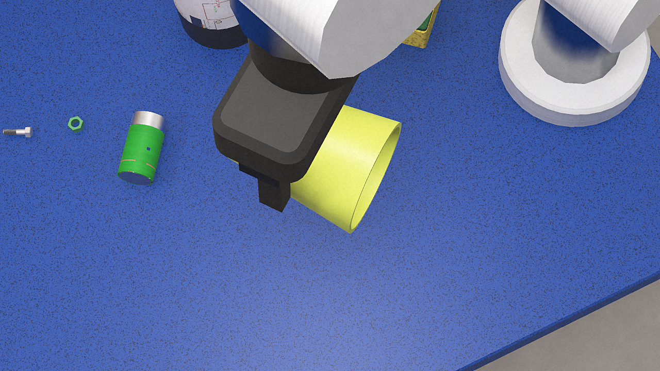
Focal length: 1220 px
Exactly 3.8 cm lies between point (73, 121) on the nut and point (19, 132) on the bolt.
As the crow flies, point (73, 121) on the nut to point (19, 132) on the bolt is 3.8 cm.
